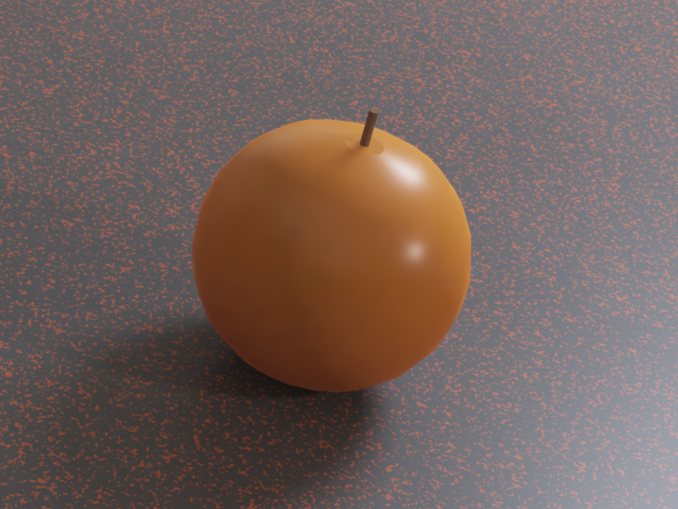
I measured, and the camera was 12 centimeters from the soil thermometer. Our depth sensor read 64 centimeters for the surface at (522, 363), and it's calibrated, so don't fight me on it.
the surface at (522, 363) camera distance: 64 centimeters.
